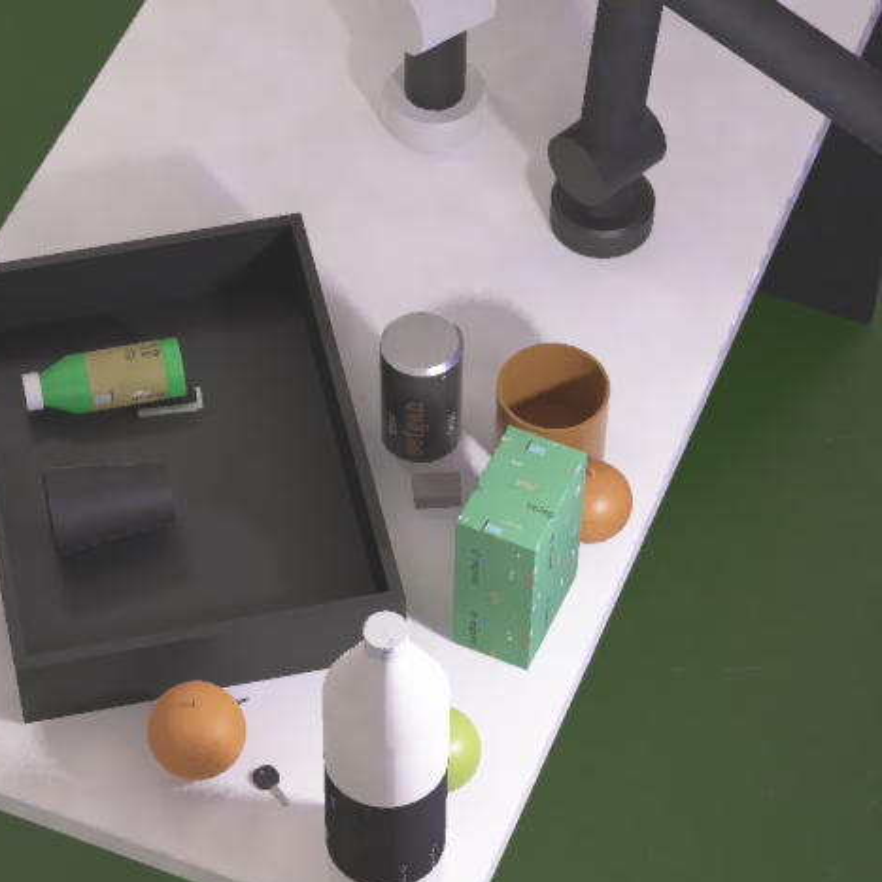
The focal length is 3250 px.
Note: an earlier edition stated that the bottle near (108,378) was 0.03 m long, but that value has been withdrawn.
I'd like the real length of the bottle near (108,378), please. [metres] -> Around 0.13 m.
